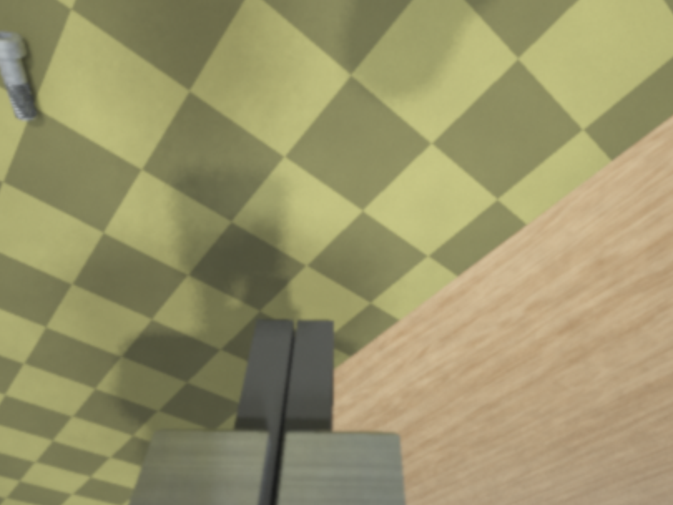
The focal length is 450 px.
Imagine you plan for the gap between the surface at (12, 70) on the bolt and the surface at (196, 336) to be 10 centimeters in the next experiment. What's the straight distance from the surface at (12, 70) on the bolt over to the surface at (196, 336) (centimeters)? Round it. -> 12 centimeters
